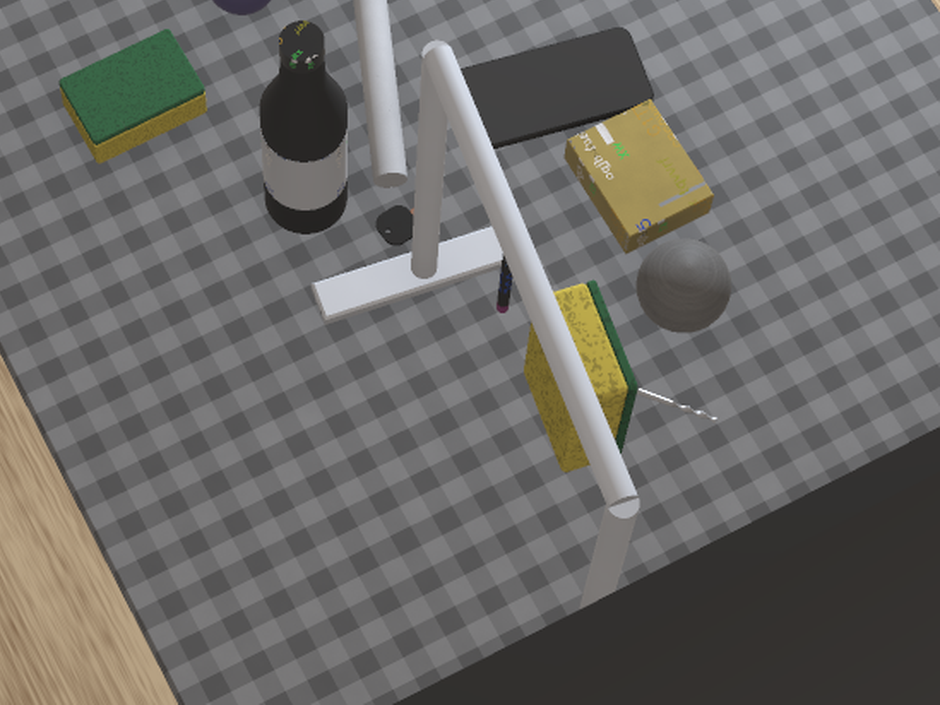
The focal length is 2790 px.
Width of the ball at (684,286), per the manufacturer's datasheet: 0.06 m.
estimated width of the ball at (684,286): 0.06 m
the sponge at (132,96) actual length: 0.09 m
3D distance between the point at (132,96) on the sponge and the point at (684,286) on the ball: 0.39 m
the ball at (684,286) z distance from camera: 1.8 m
